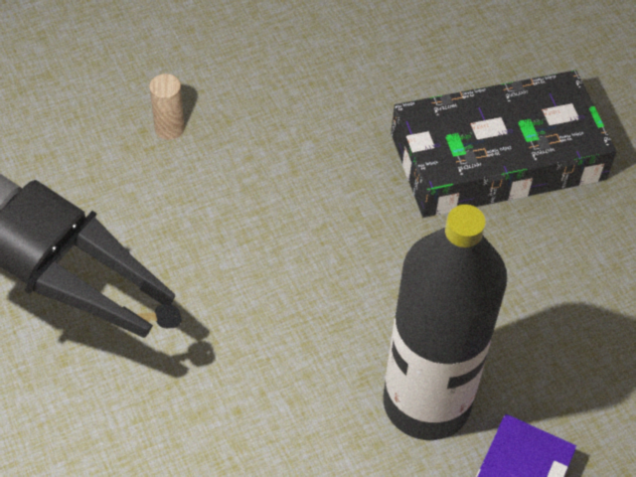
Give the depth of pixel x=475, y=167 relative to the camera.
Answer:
1372 millimetres.
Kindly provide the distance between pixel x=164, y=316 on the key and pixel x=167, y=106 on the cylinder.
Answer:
305 millimetres.
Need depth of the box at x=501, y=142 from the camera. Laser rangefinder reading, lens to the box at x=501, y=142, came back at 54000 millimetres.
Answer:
That 54000 millimetres doesn't fit this picture. I'd estimate 1392 millimetres.
